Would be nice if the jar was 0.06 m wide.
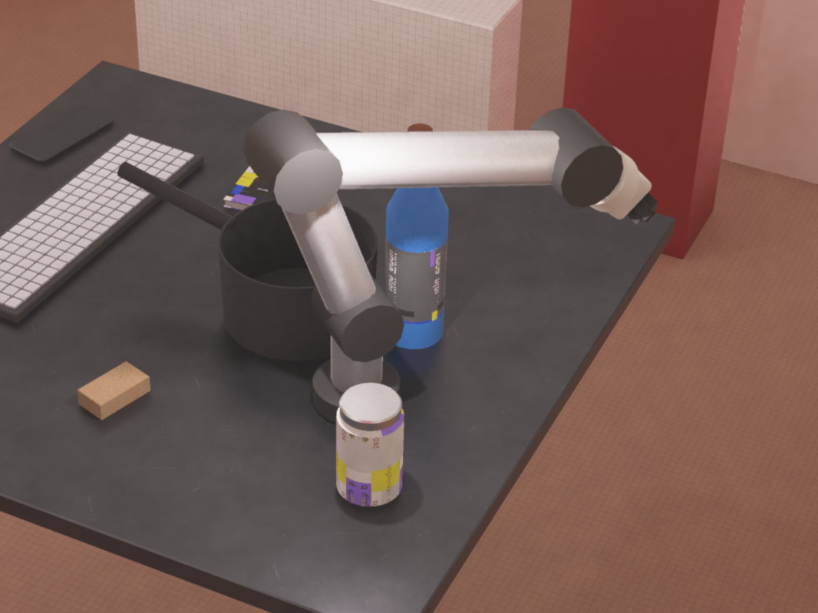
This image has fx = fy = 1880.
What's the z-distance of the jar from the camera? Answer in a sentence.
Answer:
Measured from the camera, the jar is 2.08 m away.
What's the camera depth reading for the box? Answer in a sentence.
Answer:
The depth at the box is 2.26 m.
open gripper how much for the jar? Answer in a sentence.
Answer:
The width of the jar is 0.07 m.
